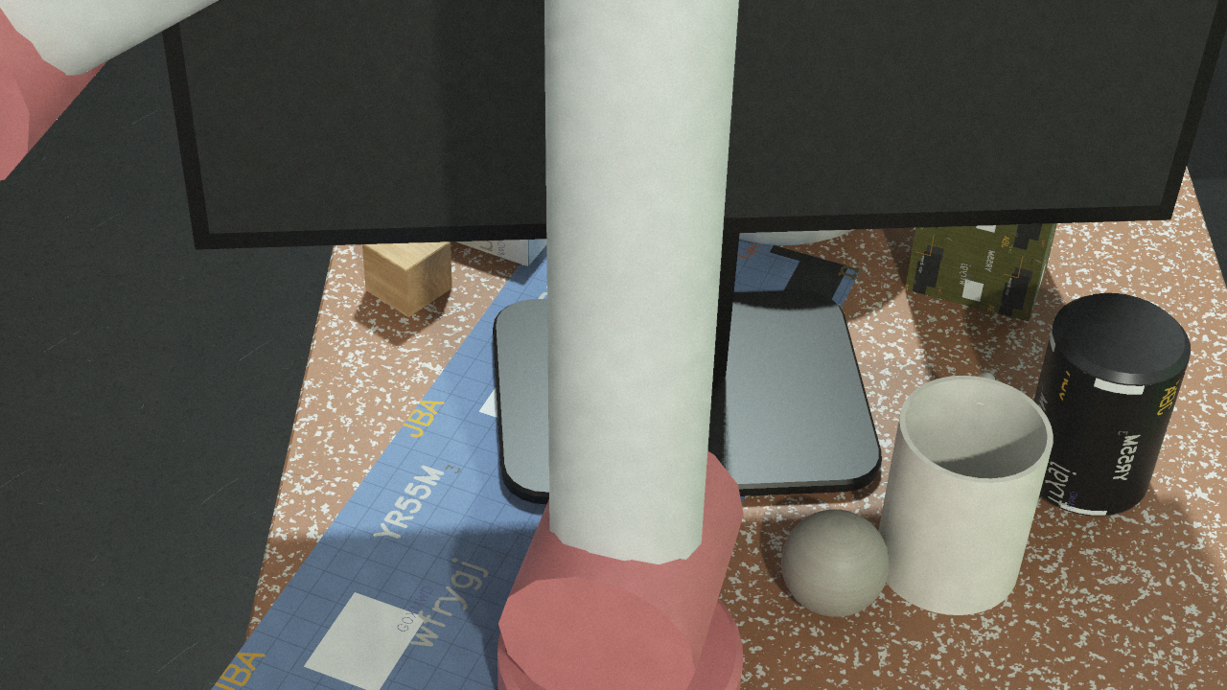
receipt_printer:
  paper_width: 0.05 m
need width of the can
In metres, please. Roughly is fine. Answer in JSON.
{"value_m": 0.07}

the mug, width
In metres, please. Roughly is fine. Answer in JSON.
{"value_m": 0.08}

